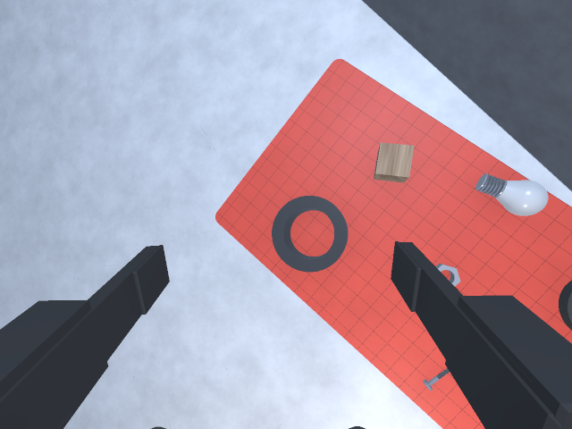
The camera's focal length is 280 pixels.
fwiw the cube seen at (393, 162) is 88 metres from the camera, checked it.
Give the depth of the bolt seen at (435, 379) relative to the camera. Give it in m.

0.404 metres or so.

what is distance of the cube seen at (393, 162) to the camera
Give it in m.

It looks closer to 0.401 metres, so I'd double-check that 88 metres.

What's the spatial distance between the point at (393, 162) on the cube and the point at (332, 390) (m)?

0.36 metres or so.

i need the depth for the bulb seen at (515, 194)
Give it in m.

Maybe 0.368 metres.

